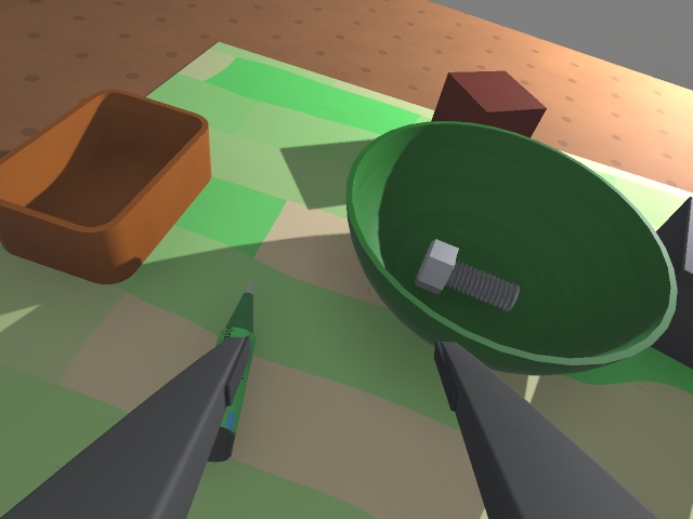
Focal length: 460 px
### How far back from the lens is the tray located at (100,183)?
26.9 centimeters.

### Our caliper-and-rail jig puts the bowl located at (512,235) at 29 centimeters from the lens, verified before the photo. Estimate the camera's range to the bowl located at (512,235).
29 centimeters.

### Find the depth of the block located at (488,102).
31.5 centimeters.

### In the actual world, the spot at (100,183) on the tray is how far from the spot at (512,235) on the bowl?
25.4 centimeters.

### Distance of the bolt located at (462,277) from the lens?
24.5 centimeters.

